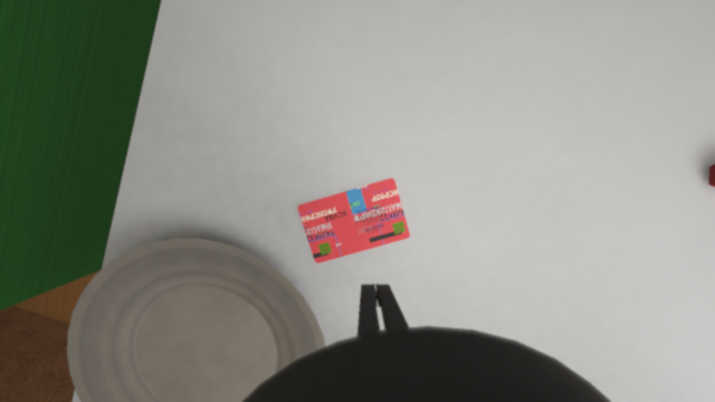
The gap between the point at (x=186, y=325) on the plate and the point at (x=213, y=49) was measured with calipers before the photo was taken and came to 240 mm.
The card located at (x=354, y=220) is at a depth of 234 mm.
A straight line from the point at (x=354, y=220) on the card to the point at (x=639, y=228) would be 245 mm long.
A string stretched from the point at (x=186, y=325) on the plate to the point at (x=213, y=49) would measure 240 mm.
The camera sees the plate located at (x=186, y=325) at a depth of 246 mm.
